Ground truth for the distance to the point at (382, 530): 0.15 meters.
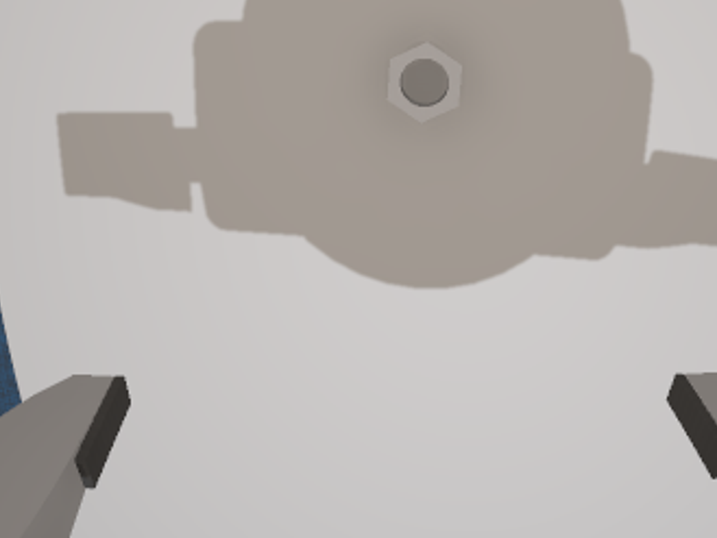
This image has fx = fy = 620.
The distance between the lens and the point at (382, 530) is 0.15 meters.
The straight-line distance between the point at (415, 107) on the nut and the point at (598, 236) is 0.04 meters.
